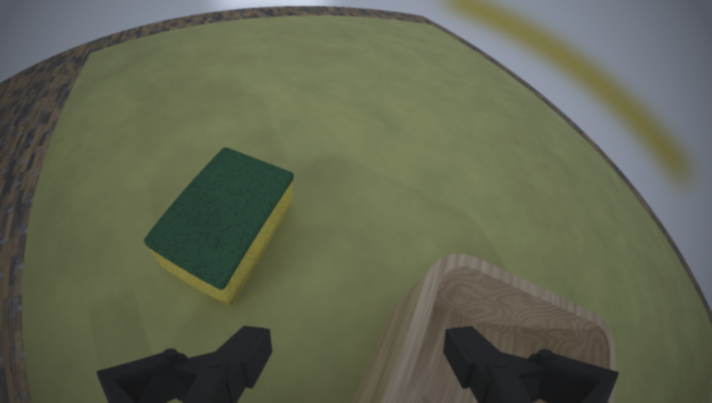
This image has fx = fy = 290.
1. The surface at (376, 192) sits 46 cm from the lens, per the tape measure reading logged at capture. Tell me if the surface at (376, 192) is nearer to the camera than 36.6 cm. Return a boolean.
false
